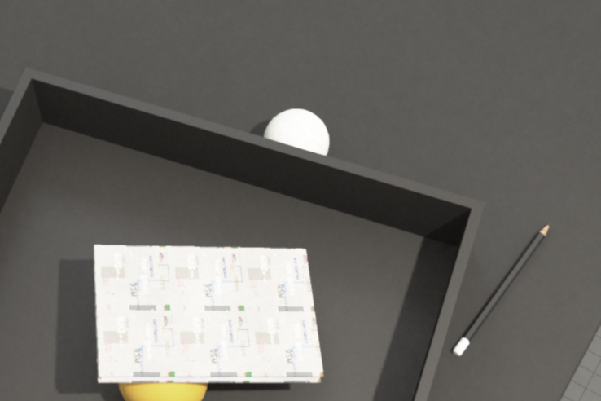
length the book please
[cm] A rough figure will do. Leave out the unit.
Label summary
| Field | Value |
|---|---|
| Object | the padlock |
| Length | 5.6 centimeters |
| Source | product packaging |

17

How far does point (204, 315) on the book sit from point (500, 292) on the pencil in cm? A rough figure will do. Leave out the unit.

26

